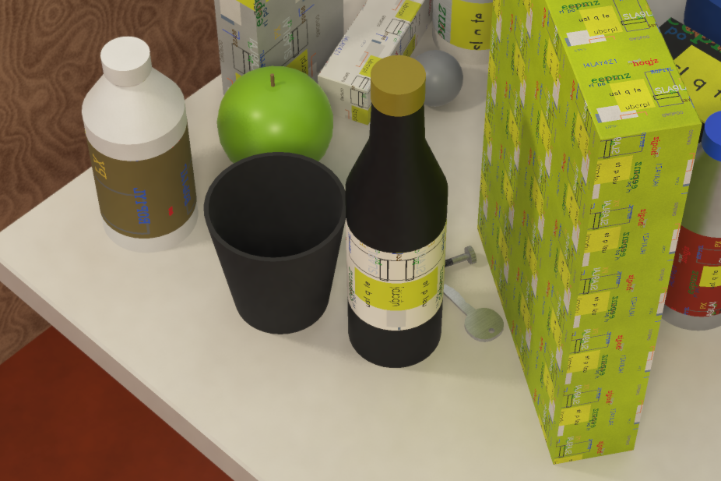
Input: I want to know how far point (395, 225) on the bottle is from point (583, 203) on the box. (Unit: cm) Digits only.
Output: 14.5
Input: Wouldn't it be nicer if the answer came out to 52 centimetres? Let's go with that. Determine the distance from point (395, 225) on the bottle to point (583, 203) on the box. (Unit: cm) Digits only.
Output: 14.5
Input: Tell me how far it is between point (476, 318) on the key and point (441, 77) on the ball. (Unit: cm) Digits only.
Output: 19
